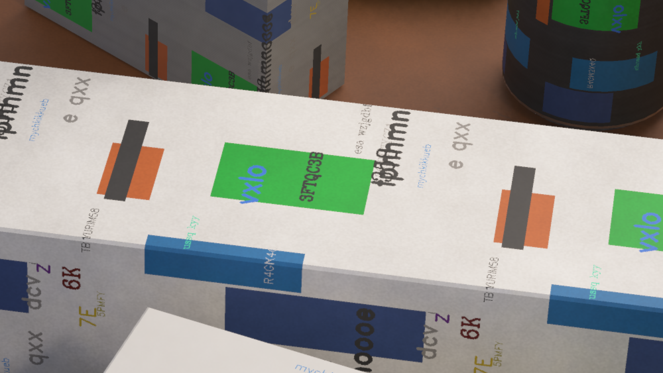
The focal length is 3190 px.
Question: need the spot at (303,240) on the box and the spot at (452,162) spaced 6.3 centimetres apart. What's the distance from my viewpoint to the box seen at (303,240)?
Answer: 81.2 centimetres

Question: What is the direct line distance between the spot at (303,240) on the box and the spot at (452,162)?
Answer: 5.1 centimetres

